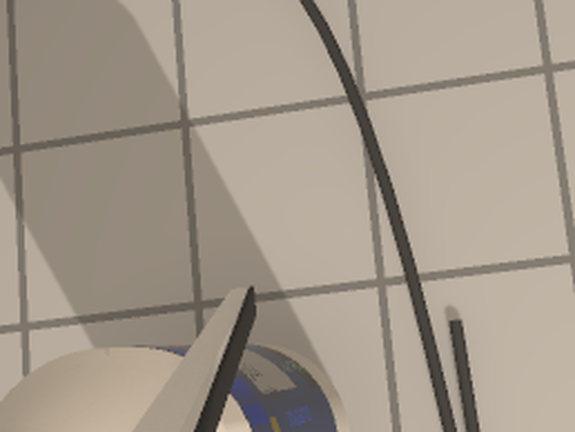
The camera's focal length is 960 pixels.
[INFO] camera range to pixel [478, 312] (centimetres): 28
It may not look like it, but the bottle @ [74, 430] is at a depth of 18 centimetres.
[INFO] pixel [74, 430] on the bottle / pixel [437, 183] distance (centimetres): 14
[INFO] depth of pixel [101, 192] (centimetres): 32
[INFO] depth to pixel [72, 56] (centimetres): 33
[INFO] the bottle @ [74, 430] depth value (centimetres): 18
